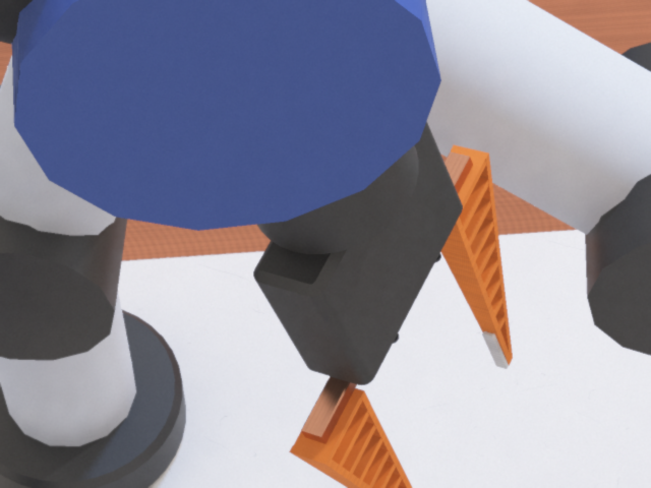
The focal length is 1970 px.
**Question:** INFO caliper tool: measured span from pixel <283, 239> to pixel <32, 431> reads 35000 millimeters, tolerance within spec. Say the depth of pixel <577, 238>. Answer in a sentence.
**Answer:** I'd say 1192 millimeters.

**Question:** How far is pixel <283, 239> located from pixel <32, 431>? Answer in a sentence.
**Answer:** I think there's been a mix-up: it looks like 492 millimeters, not 35000 millimeters.

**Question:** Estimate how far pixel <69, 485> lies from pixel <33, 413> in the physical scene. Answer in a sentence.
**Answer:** It comes to 45 millimeters.

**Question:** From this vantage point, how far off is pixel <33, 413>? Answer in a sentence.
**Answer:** It's about 1052 millimeters away.

